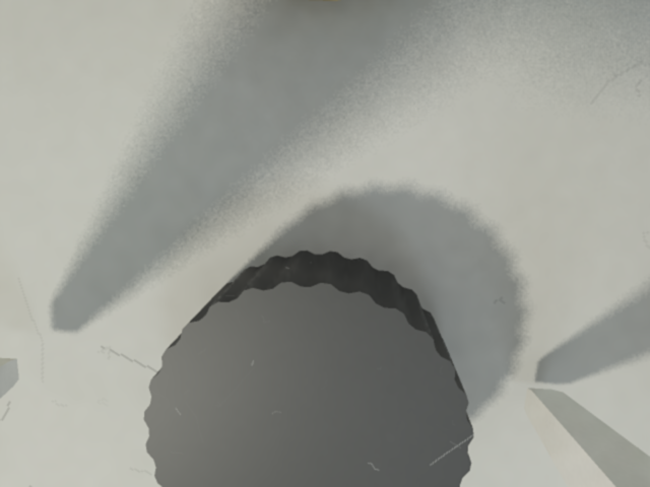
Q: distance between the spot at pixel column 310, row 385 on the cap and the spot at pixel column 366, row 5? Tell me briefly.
The distance is about 0.067 m.

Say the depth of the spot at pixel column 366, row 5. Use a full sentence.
The camera is 0.088 m from the spot at pixel column 366, row 5.

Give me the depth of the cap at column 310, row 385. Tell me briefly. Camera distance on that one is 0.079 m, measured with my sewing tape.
According to the information above, 0.079 m.

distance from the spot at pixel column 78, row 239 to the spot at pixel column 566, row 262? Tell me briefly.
0.097 m

